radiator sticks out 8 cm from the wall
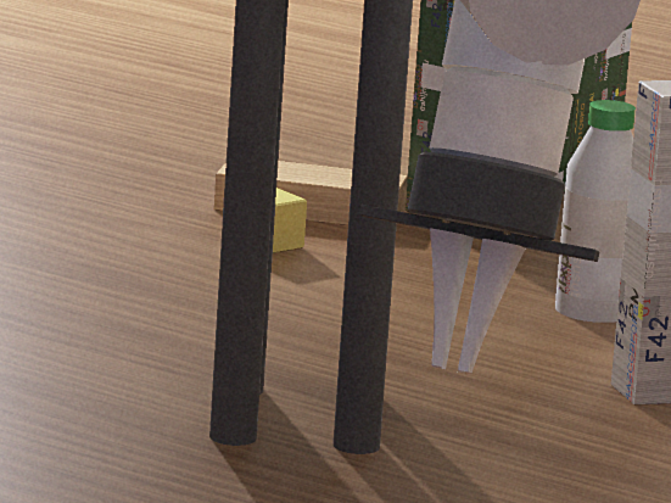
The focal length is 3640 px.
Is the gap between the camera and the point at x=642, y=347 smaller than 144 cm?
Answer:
No.
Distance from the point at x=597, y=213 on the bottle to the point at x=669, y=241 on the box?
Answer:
17 cm.
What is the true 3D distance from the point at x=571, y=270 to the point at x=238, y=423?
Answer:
36 cm.
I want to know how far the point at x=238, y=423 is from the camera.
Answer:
212 cm.
